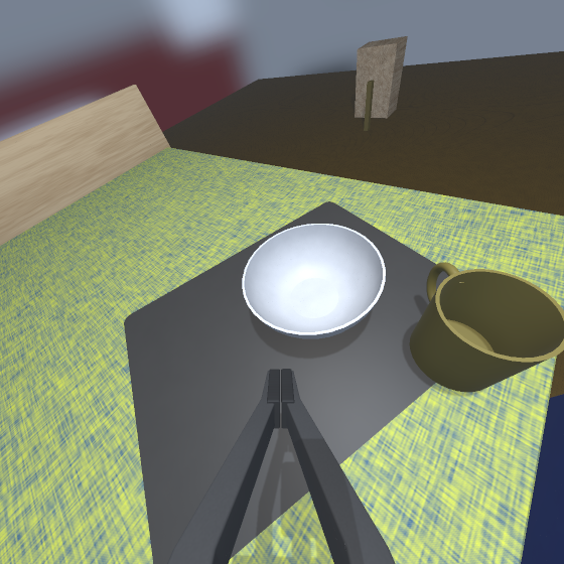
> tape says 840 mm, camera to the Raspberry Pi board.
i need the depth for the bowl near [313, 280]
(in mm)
355 mm.
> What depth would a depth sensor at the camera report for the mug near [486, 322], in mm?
244 mm.
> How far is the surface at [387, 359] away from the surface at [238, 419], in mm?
190 mm.
